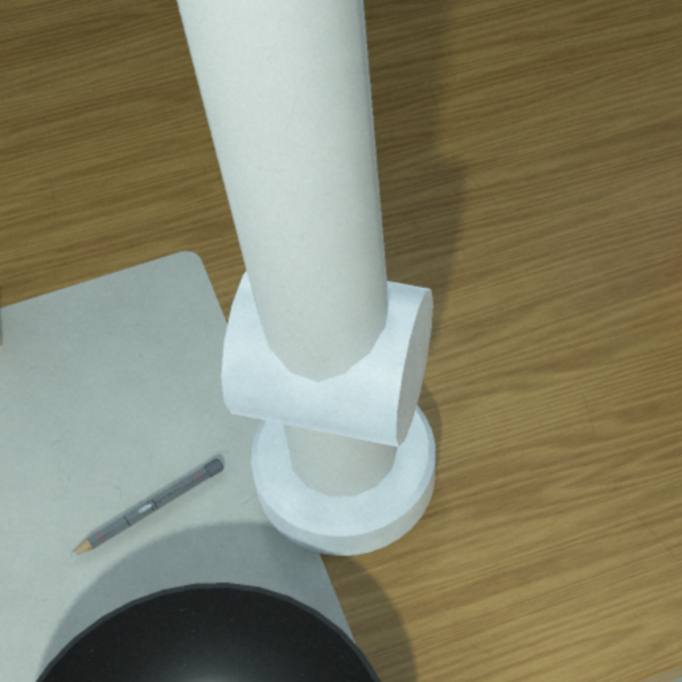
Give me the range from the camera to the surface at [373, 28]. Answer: 39.9 inches
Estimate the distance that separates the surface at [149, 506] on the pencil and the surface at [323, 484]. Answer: 4.5 inches
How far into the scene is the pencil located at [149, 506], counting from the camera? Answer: 30.9 inches
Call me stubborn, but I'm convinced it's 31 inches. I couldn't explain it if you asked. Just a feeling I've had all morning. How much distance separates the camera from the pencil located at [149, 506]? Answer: 30.9 inches
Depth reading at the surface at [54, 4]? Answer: 41.2 inches
